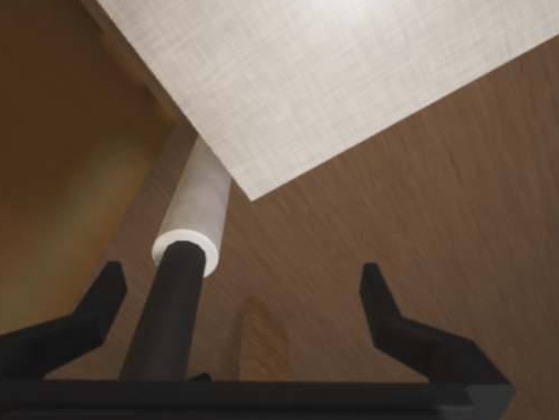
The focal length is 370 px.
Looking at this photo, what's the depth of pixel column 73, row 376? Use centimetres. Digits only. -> 202.5
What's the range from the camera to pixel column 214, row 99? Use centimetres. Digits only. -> 40.6
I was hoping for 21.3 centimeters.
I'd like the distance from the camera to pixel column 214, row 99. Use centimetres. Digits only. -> 40.6
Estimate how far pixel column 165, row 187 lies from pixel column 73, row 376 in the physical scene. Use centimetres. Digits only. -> 134.2
